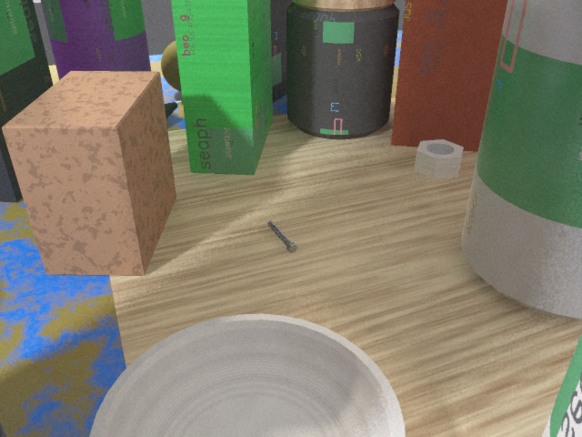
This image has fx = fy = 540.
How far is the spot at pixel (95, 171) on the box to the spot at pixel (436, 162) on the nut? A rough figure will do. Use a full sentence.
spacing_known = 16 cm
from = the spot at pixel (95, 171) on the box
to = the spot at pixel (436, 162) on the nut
Measured point to point, the spot at pixel (95, 171) on the box and the spot at pixel (436, 162) on the nut are 16 cm apart.
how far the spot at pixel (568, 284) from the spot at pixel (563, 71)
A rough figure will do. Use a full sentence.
The Euclidean distance from the spot at pixel (568, 284) to the spot at pixel (563, 71) measures 7 cm.
